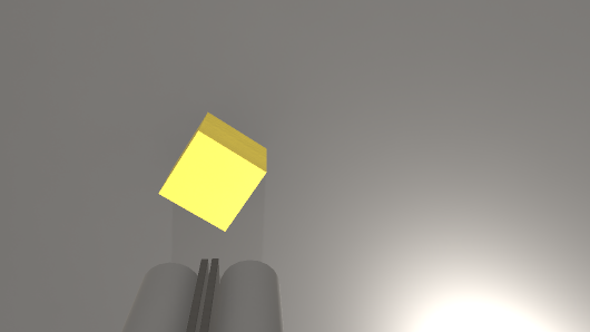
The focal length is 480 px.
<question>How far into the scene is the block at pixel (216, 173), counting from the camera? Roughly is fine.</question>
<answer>The camera is 17cm from the block at pixel (216, 173).</answer>
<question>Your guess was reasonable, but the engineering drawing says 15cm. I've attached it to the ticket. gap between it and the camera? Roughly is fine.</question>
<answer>15cm, going by the figure you gave.</answer>
